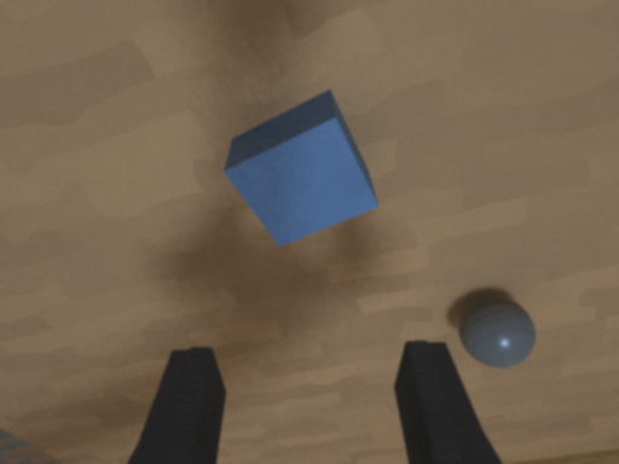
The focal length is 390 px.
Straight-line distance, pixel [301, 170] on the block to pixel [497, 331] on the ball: 0.149 metres.
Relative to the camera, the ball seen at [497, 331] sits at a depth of 0.22 metres.
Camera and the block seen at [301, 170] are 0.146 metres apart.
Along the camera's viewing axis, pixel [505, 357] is 0.207 metres out.
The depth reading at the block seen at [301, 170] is 0.146 metres.
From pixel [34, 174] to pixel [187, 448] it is 0.154 metres.
